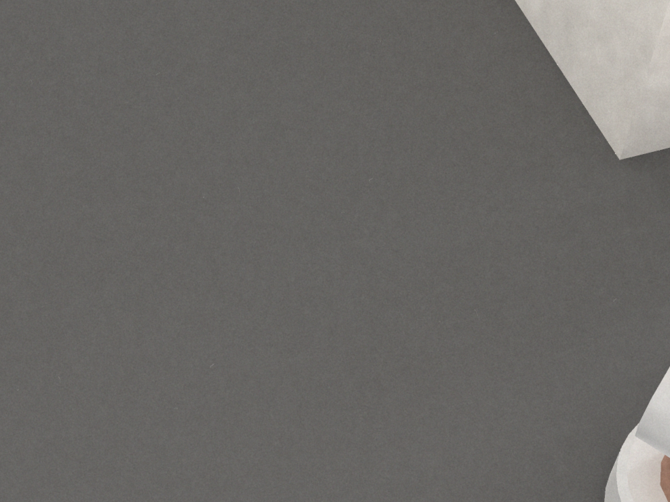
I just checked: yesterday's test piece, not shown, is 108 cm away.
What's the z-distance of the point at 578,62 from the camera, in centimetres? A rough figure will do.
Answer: 75
